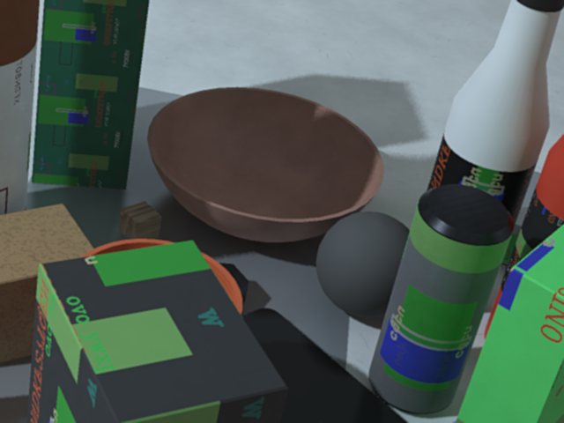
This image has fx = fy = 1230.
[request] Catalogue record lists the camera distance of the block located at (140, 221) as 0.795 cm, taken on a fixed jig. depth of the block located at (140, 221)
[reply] About 0.795 m, going by the photo. Is 0.795 cm a typo?
